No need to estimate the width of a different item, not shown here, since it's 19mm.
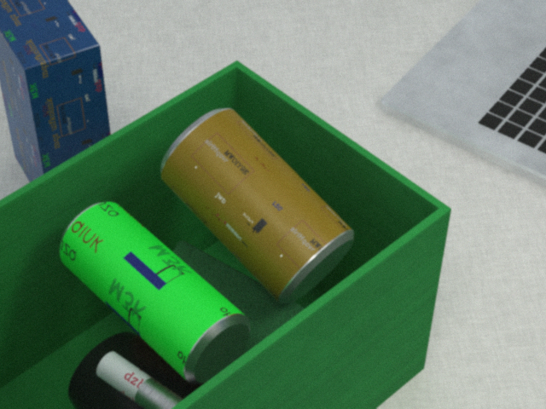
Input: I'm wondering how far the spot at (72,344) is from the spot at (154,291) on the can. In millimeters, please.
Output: about 183mm
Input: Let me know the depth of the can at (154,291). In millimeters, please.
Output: about 724mm
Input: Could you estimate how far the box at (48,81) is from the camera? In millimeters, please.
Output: about 872mm
